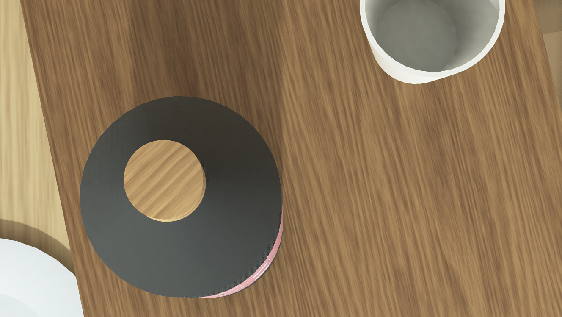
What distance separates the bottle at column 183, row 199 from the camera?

About 48.8 centimetres

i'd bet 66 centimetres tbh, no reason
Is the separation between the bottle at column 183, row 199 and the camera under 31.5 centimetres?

No

